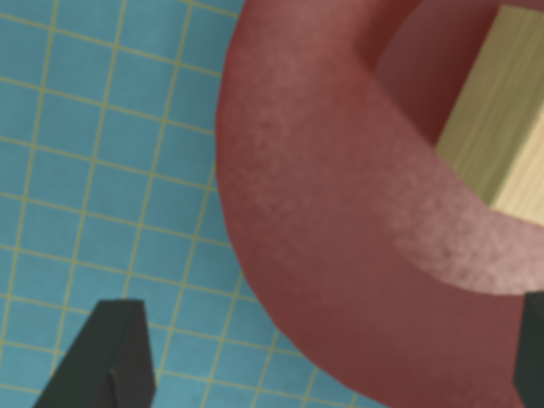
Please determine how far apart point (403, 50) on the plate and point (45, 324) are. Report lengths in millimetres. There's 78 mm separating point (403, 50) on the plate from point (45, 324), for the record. 78
